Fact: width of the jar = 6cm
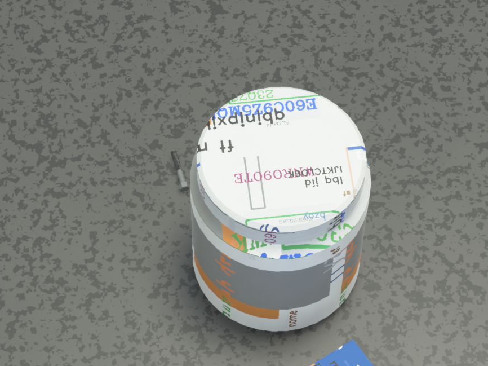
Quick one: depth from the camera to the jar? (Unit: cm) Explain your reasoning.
Physical span = 6.0 cm, as given
Edge pixels: (191, 209), (367, 209)
Span in the image = 367 - 191 = 176 px
Focal length ≈ 1680 px
Depth = focal length × physical span / span in the image = 1680 × 6.0 / 176 = 57.3 cm
